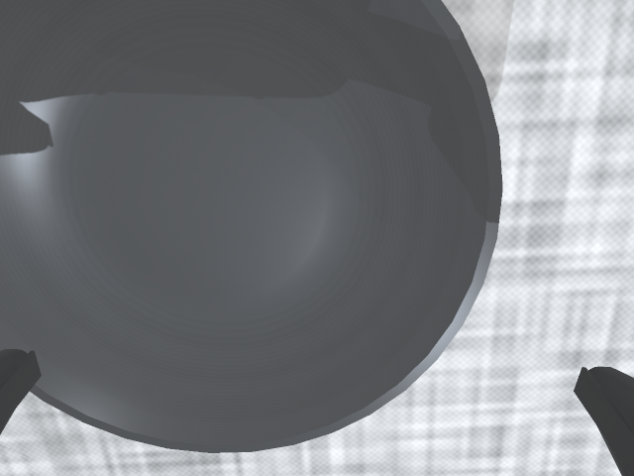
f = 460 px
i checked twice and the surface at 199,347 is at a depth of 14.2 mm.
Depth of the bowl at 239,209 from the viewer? ~12.9 cm
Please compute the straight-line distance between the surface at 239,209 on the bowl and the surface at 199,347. ~4.6 cm
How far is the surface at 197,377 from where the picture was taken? ~14 cm
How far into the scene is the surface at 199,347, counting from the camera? 14.2 mm can't be right. It looks like about 14.2 cm.
